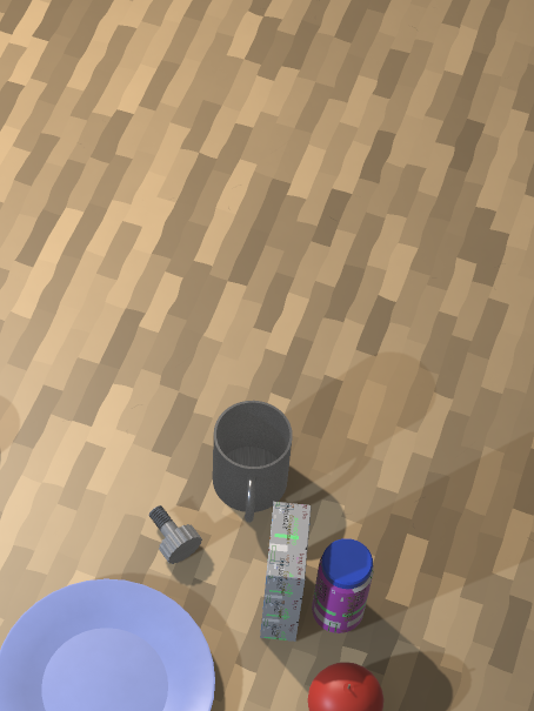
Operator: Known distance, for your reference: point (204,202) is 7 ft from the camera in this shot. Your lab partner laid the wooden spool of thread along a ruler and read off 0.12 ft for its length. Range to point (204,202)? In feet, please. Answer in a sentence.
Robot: I'll go with the given 7 ft.
